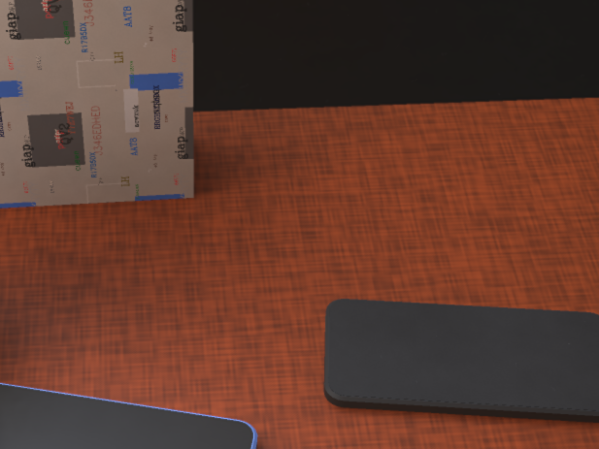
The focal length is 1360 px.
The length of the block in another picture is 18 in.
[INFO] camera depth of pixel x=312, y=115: 32.7 in.
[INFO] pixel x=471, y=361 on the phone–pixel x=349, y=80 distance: 55.1 in.
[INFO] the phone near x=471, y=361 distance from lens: 26.7 in.
